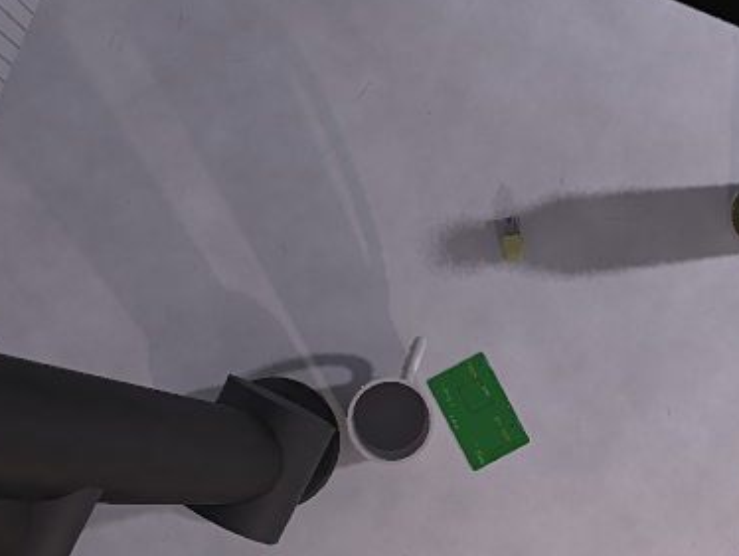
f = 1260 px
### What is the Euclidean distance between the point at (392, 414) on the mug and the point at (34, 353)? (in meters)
It comes to 0.304 m.

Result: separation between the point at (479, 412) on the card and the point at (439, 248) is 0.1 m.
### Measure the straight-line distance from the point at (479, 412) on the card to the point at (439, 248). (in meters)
It comes to 0.1 m.

